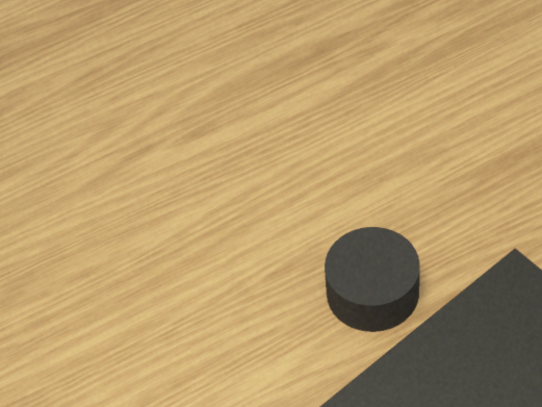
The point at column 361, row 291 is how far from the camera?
90 centimetres
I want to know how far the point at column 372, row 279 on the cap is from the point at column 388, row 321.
2.5 centimetres
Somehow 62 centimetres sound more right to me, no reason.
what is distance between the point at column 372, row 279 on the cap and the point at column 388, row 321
2.5 centimetres
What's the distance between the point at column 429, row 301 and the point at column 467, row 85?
15.9 centimetres
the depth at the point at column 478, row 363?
87.1 centimetres
